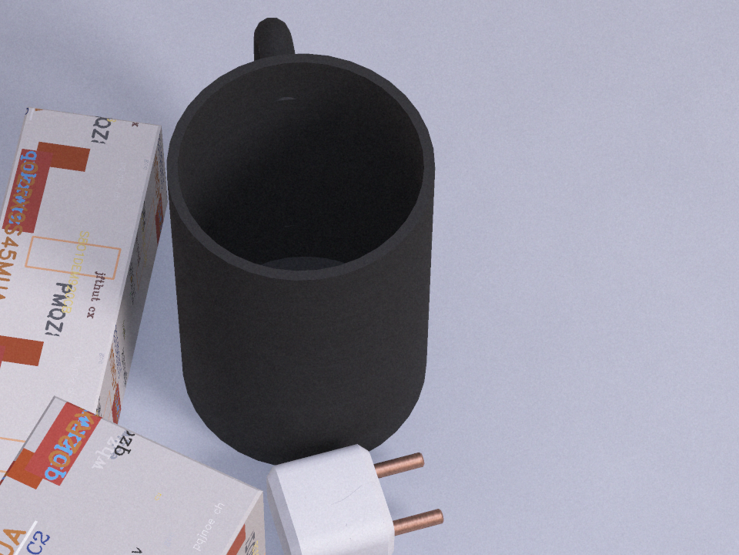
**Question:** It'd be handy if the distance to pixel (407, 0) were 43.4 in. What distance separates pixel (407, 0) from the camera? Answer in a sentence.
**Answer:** Seen from the camera, pixel (407, 0) lies at a depth of 43.2 in.

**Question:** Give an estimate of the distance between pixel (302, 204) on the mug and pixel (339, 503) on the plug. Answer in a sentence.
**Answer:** Taking depth into account, pixel (302, 204) on the mug and pixel (339, 503) on the plug are 3.7 in apart.

